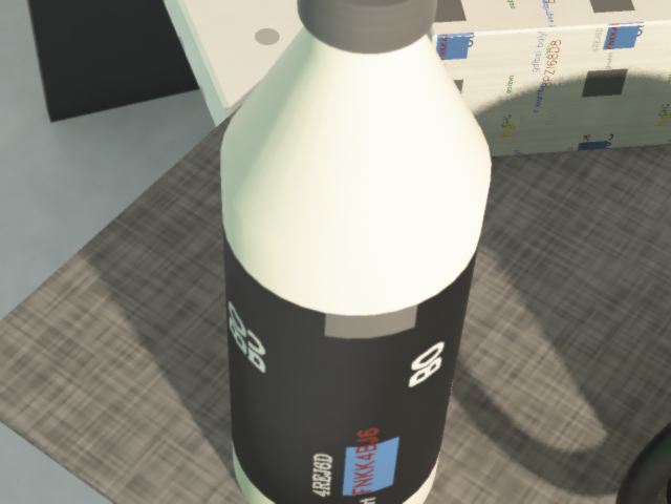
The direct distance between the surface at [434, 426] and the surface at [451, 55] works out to 0.15 metres.
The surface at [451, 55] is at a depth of 0.48 metres.
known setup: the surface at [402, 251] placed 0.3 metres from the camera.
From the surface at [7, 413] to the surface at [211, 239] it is 0.09 metres.
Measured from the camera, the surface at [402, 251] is 0.3 metres away.
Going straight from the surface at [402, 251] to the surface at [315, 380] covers 0.05 metres.
